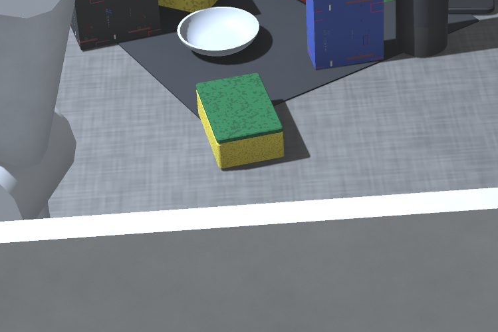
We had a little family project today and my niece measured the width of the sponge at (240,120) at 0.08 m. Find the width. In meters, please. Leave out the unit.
0.08
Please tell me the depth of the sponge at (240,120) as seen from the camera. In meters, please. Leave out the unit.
1.6
